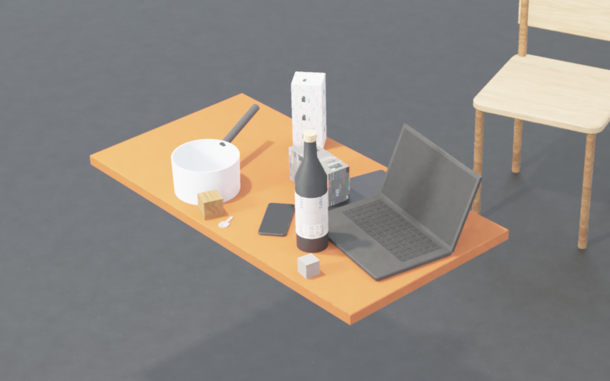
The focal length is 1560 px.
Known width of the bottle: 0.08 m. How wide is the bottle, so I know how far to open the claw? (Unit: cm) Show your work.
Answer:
True size = 8.0 cm (from the question)
There's nothing to calculate: the width is 8.0 cm.
